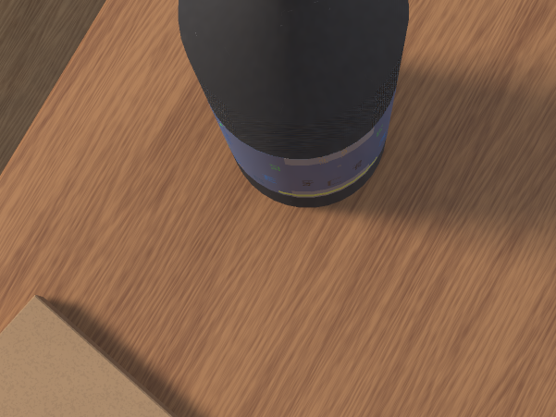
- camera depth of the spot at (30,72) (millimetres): 1477
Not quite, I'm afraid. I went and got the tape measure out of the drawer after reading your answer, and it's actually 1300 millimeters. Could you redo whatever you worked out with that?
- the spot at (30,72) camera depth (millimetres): 1300
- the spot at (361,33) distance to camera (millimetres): 399
